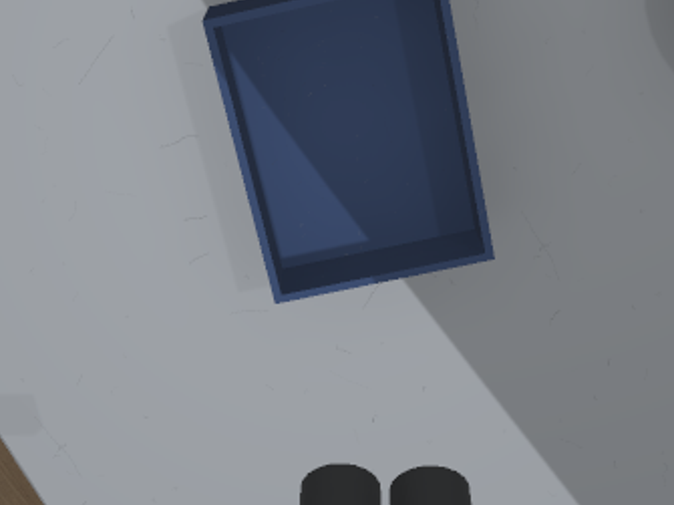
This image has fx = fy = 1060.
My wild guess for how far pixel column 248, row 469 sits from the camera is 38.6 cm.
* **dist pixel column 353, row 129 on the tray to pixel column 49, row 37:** 9.8 cm.
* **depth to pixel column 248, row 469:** 38 cm.
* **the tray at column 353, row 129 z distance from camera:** 32.9 cm.
